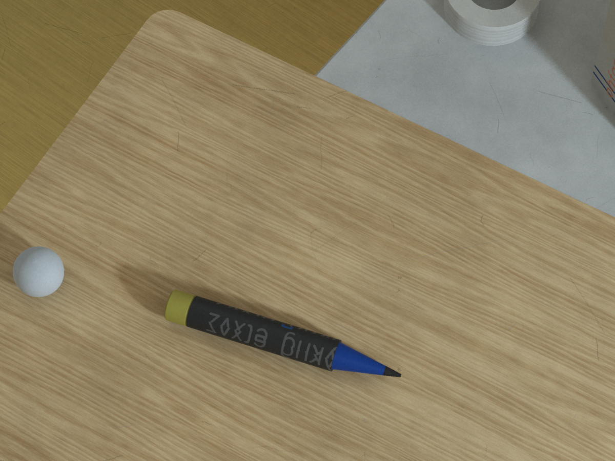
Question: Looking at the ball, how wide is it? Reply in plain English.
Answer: Approximately 2.7 cm.

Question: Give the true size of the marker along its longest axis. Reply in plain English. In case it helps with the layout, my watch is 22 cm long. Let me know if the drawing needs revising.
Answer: It's about 13.1 cm long.

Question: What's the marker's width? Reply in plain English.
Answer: 1.7 cm, roughly.

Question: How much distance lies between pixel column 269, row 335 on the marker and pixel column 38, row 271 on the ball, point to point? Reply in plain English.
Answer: Close to 12.9 cm.

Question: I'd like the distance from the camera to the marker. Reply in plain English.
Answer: Close to 87.8 cm.

